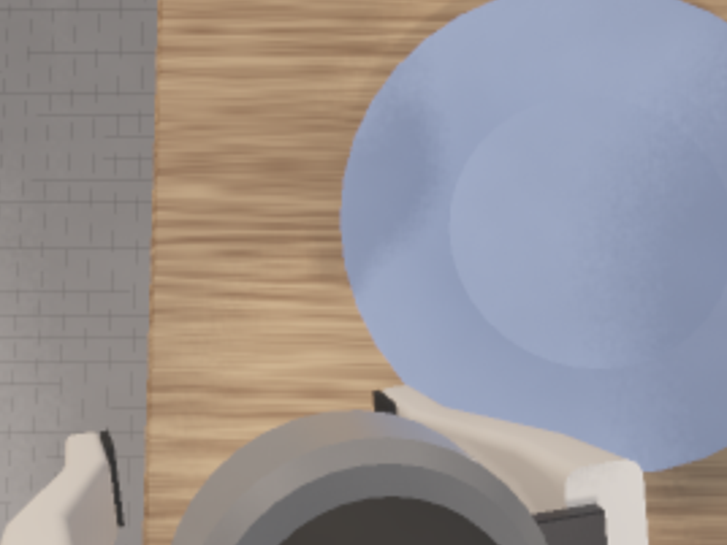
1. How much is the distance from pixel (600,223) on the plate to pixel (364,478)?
302 mm
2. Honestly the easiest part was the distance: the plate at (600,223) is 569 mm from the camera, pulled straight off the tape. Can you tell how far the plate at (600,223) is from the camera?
569 mm
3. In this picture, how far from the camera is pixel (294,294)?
563 mm
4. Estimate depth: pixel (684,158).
577 mm
